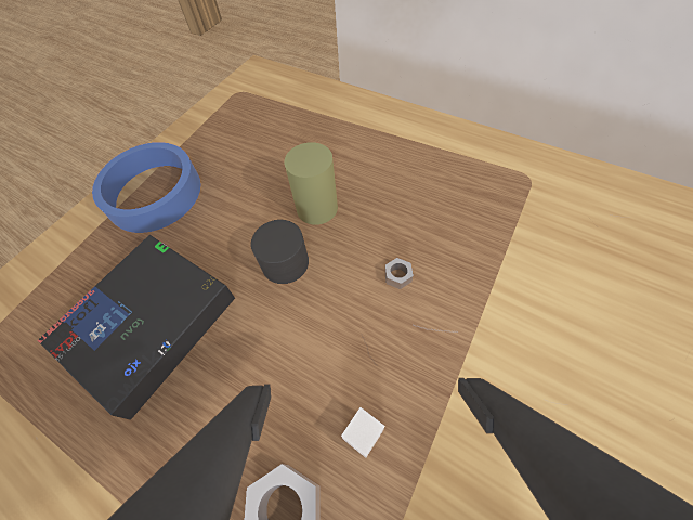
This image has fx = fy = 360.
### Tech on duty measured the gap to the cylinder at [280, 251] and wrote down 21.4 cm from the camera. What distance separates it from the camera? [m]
No need to estimate: it's 0.214 metres.

